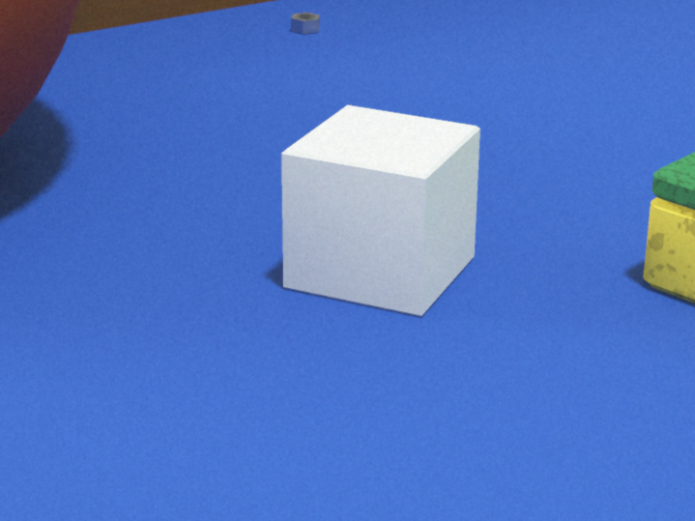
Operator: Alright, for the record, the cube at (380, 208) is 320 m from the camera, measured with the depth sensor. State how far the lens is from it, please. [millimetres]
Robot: It looks closer to 319 millimetres, so I'd double-check that 320 m.
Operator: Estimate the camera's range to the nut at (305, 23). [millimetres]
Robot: About 520 millimetres.
